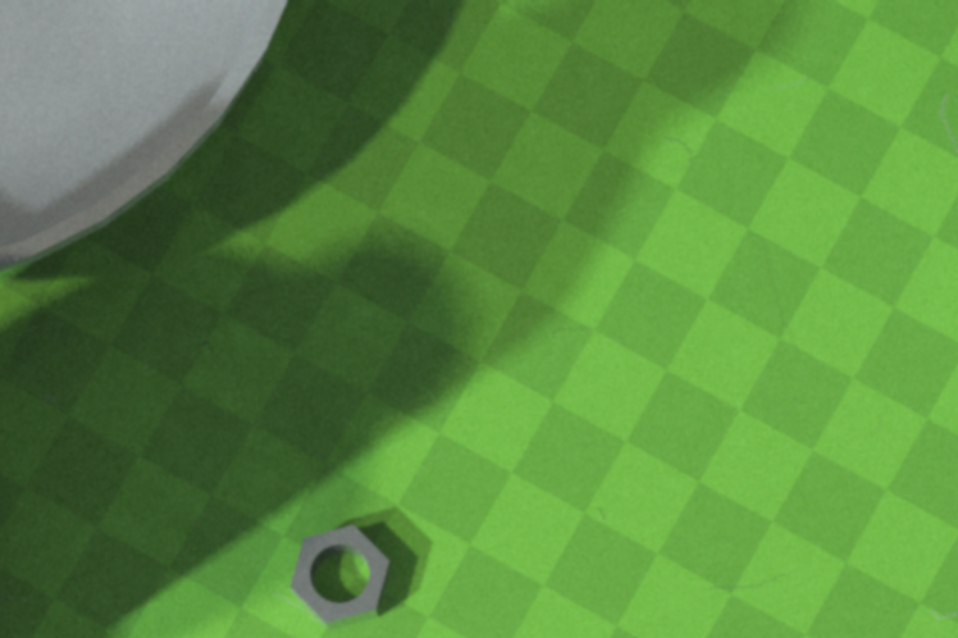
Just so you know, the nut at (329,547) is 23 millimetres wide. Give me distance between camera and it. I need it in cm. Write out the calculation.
True size ≈ 2.3 cm (given)
Edges: (303, 539), (378, 614)
Size in the image = sqrt((378 - 303)^2 + (614 - 539)^2) = 106 px
Focal length ≈ 3840 px
Depth = focal length * true size / size in the image = 3840 * 2.3 / 106 = 83.3 cm
